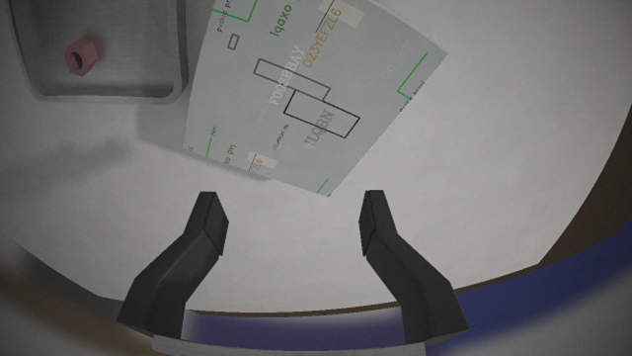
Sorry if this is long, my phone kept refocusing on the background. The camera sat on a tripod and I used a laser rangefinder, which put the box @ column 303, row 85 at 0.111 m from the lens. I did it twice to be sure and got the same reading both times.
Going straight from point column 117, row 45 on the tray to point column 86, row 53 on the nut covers 0.021 m.
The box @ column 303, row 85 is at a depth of 0.111 m.
